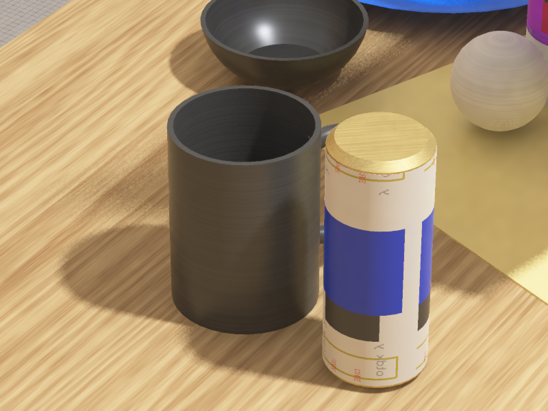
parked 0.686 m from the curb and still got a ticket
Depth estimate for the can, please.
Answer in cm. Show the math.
Physical size ~ 13.9 cm
Opposite edges: (373, 388), (382, 113)
Apparent size = sqrt((382 - 373)**2 + (388 - 113)**2) = 275 px
Focal length ~ 2390 px
Distance = focal length * physical size / apparent size = 2390 * 13.9 / 275 = 120.8 cm
